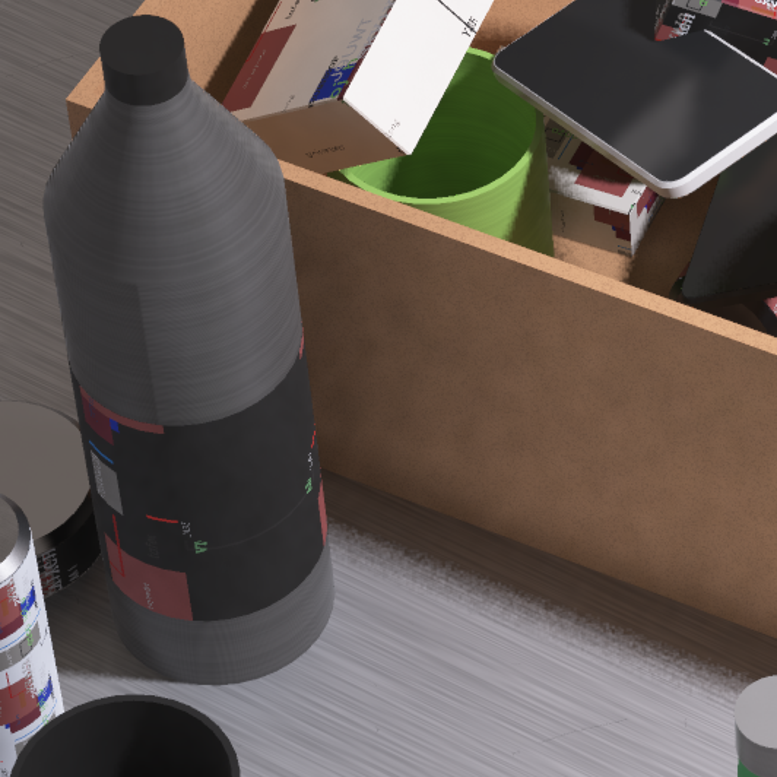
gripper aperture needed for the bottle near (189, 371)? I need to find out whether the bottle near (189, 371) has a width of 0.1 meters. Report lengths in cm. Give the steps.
Depth ≈ 215.3 cm
Endpoints: (68, 364), (303, 334)
Size in the image = √((303 − 68)² + (364 − 334)²) = 237 px
Focal length ≈ 5810 px
Physical size = depth × size in the image ÷ focal length = 215.3 × 237 ÷ 5810 = 8.8 cm
